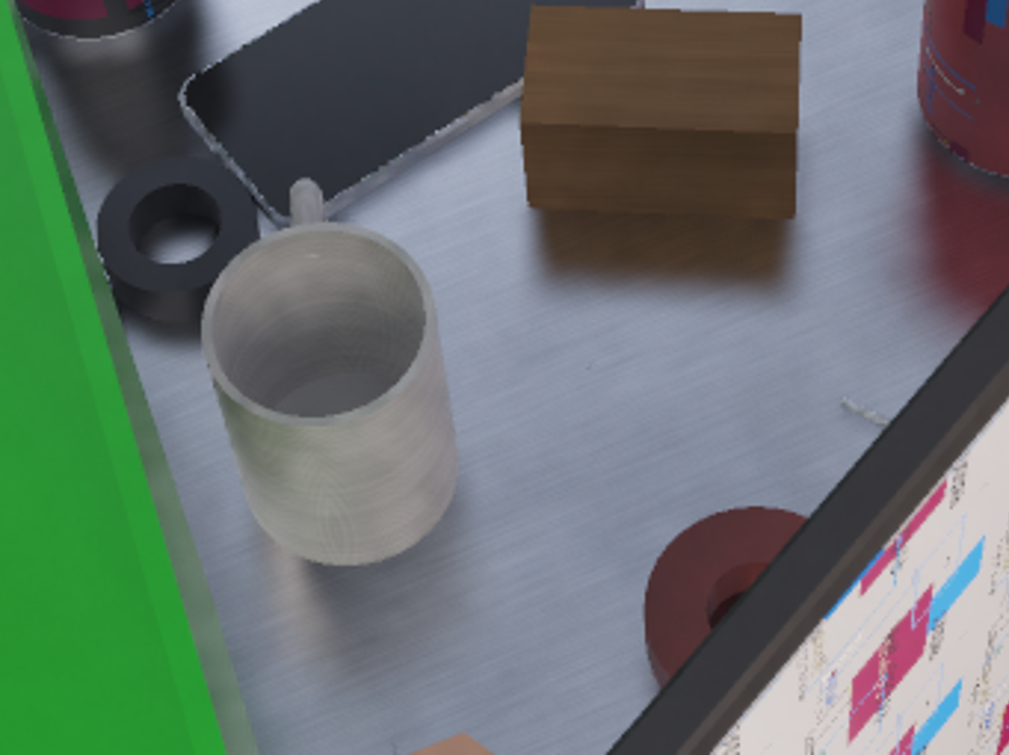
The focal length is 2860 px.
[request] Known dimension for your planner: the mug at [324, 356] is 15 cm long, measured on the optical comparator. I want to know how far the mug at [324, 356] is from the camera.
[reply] roughly 122.6 cm
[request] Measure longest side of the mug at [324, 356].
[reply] 15 cm
